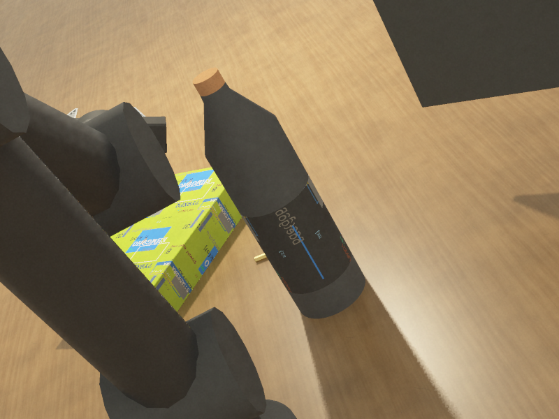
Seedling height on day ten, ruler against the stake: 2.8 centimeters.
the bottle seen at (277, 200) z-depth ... 95.7 centimeters
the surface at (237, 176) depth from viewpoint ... 94.3 centimeters
